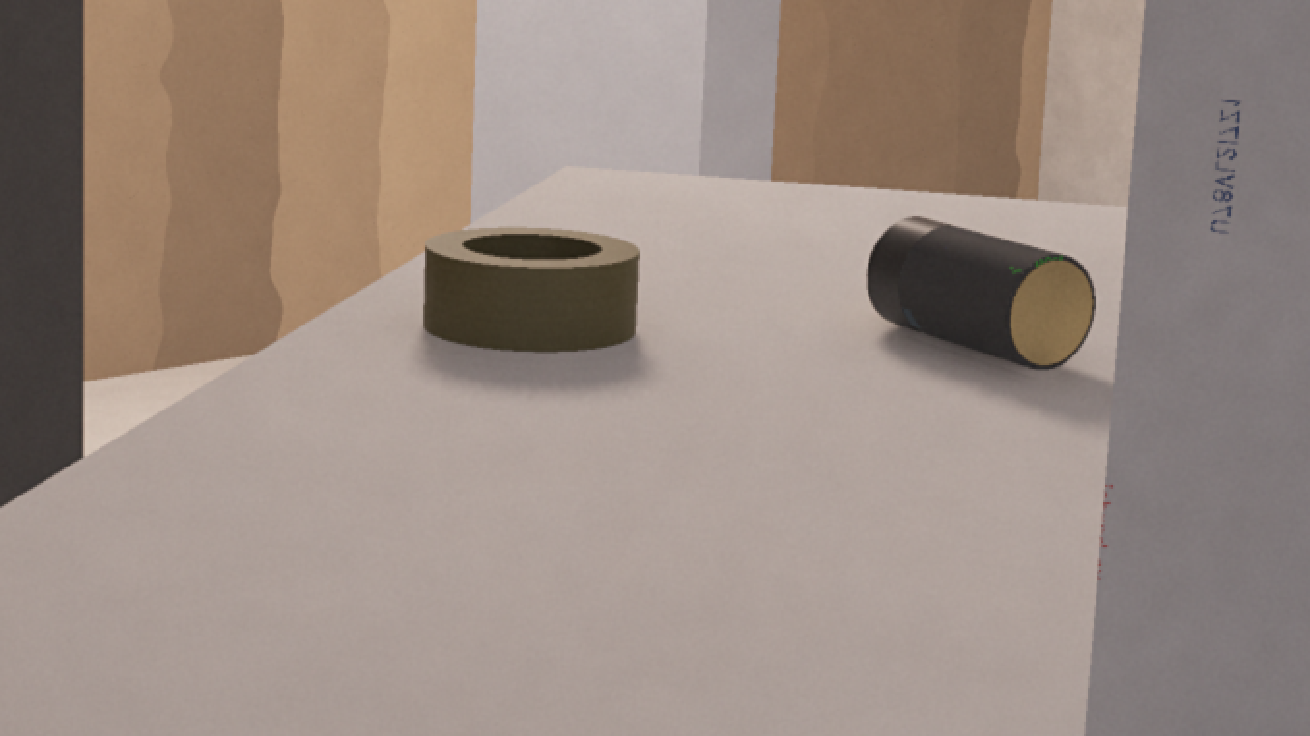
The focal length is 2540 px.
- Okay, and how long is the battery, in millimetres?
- I'd say 55 millimeters.
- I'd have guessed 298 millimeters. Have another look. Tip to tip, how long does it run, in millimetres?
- I make the battery about 55 millimeters.
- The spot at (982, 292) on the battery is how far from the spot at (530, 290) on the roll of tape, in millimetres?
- I'd say 99 millimeters.
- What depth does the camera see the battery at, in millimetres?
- Approximately 557 millimeters.
